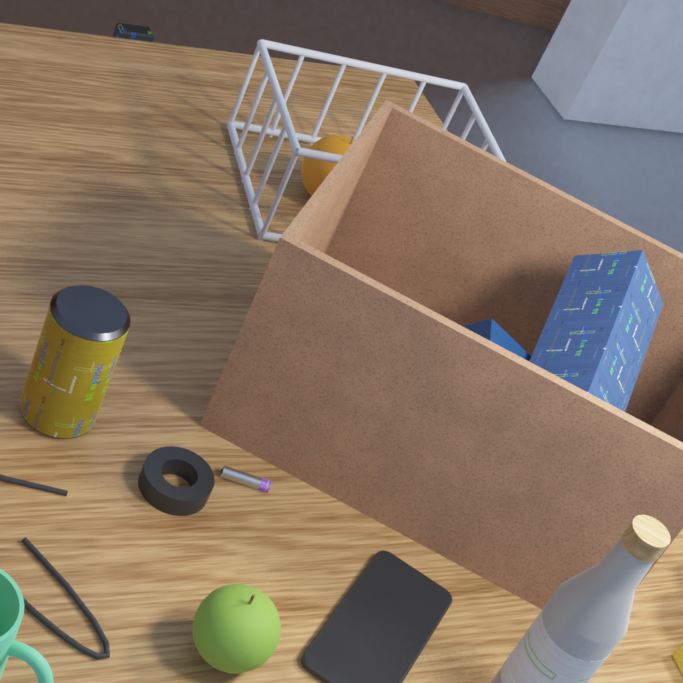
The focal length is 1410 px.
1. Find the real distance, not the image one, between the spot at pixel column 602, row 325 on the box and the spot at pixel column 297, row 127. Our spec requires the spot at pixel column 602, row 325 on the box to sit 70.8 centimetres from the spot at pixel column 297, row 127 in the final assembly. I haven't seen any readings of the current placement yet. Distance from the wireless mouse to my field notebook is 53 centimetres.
approximately 61.5 centimetres
